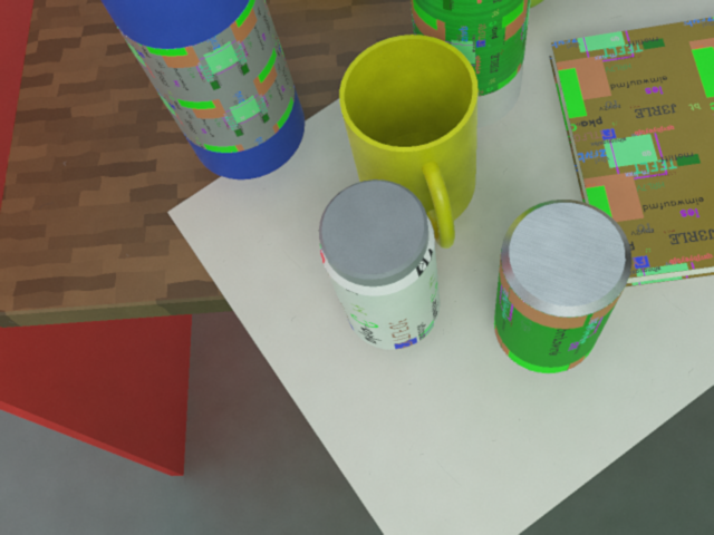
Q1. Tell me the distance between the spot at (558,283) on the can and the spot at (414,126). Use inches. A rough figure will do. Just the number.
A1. 8

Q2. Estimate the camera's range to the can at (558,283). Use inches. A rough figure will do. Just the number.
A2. 16

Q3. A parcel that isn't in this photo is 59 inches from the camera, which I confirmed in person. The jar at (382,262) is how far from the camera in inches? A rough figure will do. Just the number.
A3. 16

